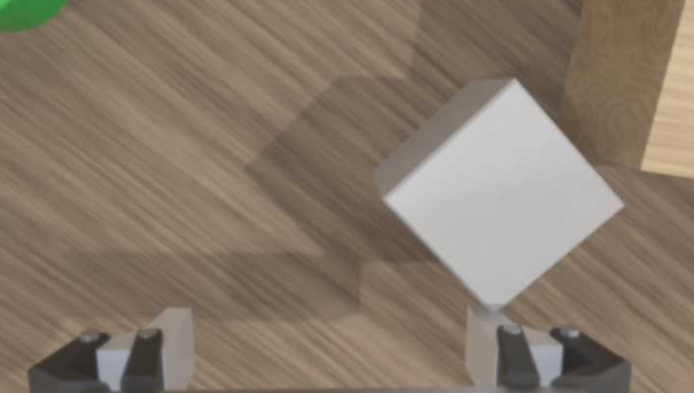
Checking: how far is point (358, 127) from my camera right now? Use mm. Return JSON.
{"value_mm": 187}

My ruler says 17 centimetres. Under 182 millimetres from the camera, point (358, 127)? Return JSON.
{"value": true}

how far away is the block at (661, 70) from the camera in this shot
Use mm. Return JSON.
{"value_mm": 120}

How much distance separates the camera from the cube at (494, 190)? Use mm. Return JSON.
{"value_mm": 131}

